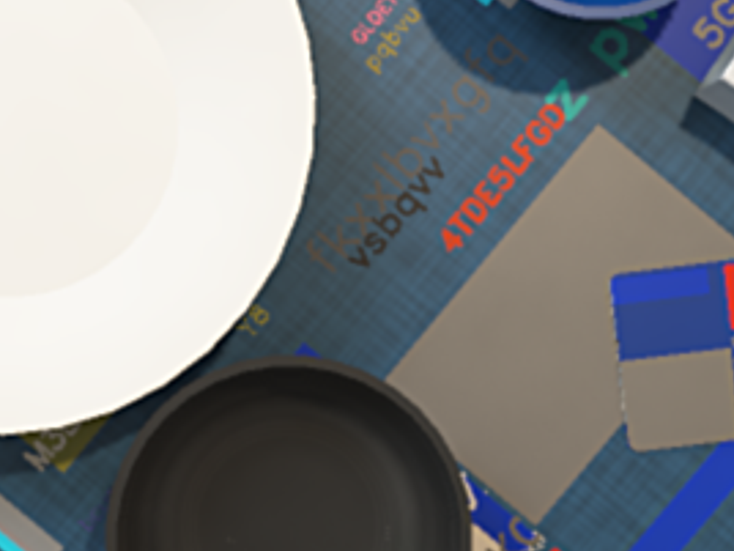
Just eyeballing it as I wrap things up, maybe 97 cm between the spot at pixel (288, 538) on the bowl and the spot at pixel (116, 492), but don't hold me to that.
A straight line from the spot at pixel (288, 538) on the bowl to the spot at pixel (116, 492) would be 6 cm long.
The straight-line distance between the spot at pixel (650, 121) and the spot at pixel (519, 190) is 4 cm.
